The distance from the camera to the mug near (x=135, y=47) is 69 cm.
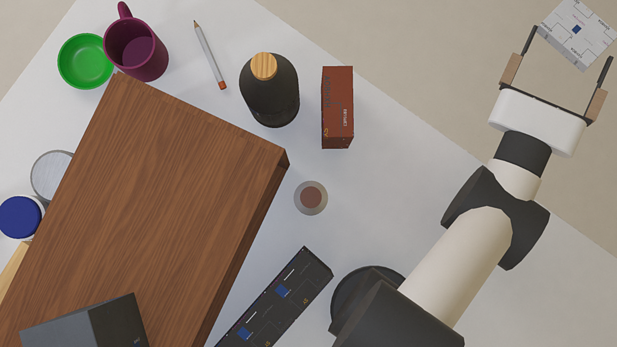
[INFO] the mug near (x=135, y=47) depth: 69 cm.
